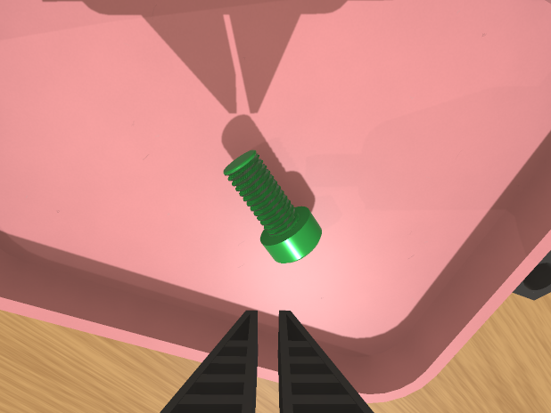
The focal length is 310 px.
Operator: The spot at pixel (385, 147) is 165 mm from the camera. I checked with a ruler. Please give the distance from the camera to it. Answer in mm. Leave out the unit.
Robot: 165
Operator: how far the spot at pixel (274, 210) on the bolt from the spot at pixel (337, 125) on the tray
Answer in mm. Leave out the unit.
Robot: 55
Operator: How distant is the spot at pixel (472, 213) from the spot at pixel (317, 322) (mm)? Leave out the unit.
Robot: 120
